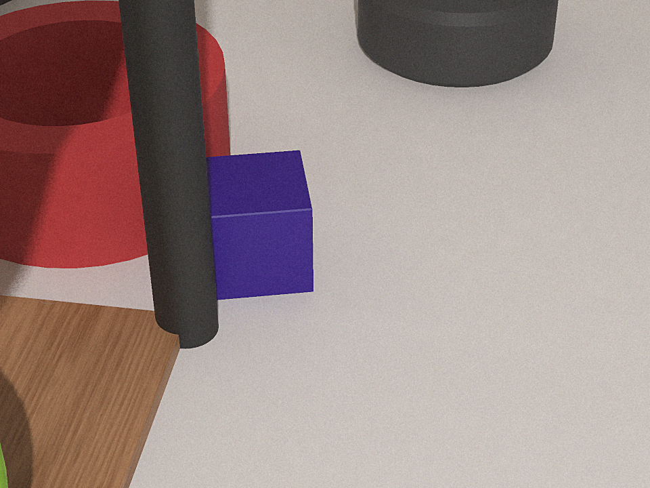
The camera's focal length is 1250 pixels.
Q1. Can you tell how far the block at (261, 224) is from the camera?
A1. 16 inches

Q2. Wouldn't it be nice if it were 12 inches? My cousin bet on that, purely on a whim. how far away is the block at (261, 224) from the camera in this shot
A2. 16 inches

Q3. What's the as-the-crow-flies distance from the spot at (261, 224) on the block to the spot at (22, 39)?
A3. 5.4 inches

